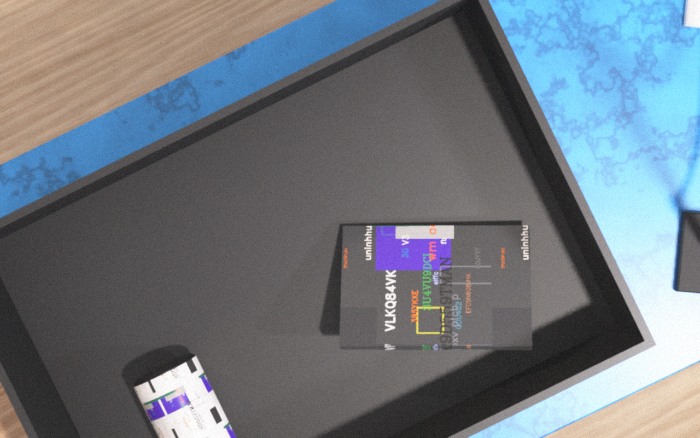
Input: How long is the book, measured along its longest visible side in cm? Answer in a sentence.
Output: It's about 20 cm long.
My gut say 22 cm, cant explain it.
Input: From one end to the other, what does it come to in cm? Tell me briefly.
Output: Approximately 20 cm.
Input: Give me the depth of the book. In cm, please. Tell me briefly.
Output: Maybe 170 cm.
